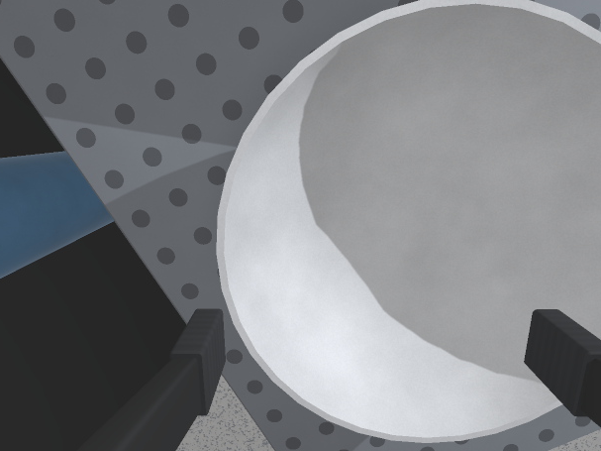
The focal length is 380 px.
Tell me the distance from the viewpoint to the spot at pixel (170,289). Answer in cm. 20.7
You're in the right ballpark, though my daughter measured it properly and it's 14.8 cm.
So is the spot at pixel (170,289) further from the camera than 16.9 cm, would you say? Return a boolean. false
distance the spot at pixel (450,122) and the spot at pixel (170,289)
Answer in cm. 11.9
